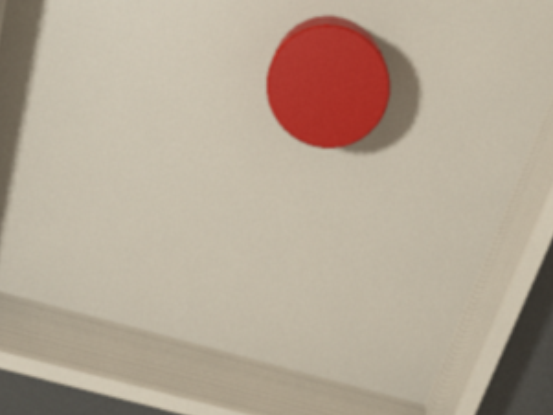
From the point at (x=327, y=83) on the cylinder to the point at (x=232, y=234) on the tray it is 8.7cm.
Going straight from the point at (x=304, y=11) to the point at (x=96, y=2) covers 7.9cm.
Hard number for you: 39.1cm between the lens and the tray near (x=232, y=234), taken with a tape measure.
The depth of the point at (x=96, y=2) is 36.2cm.
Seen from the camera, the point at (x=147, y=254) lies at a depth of 39.7cm.
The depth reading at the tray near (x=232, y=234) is 39.1cm.
